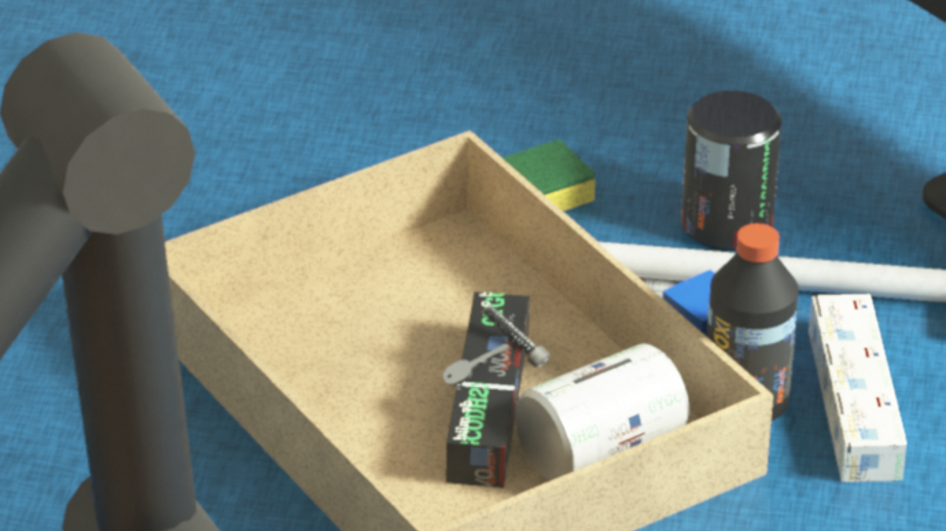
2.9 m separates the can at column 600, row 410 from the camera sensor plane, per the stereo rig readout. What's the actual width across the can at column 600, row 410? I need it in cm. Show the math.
Depth ~ 290.0 cm (given)
Edges: (583, 368), (617, 451)
Size in pixels = sqrt((617 - 583)**2 + (451 - 368)**2) = 90 px
Focal length ~ 3660 px
True size = depth * size in pixels / focal length = 290.0 * 90 / 3660 = 7.1 cm
